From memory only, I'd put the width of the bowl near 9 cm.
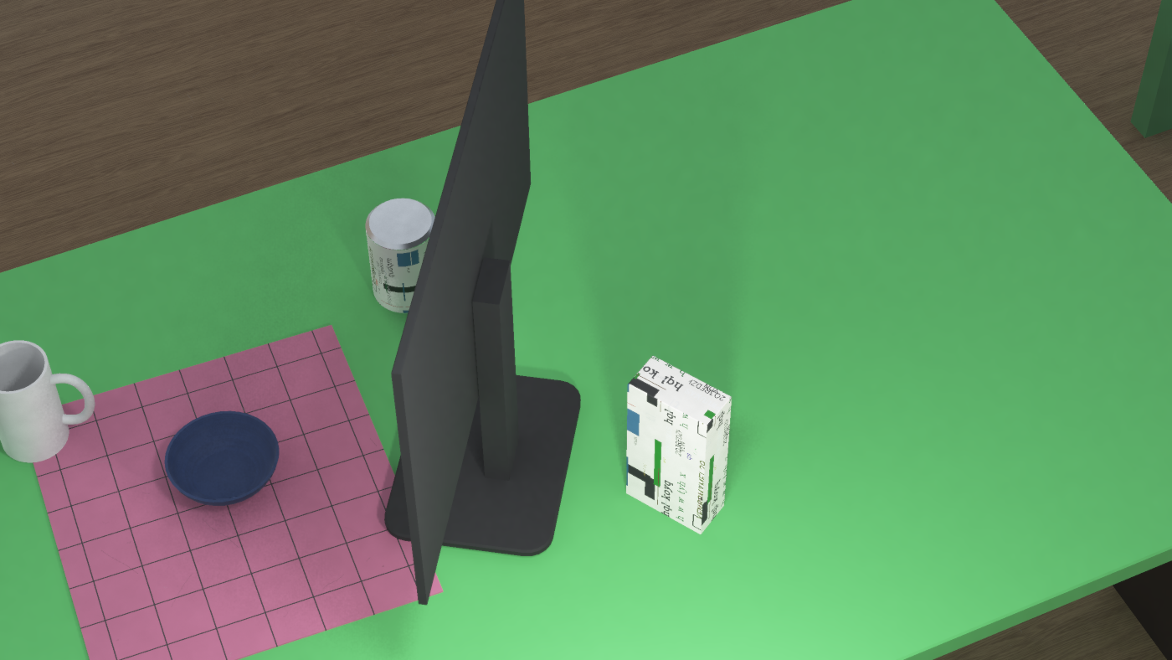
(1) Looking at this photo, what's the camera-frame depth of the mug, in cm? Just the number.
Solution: 217
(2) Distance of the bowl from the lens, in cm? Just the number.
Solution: 223
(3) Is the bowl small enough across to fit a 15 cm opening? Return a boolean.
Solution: true
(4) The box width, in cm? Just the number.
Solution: 10
